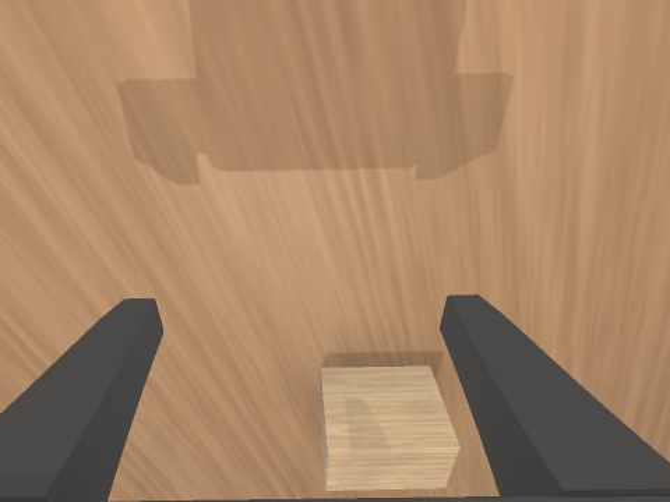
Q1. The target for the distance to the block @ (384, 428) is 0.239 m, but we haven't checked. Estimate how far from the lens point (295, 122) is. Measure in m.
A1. 0.139 m.

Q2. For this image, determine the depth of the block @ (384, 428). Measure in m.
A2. 0.179 m.

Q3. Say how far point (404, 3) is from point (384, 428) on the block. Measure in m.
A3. 0.162 m.

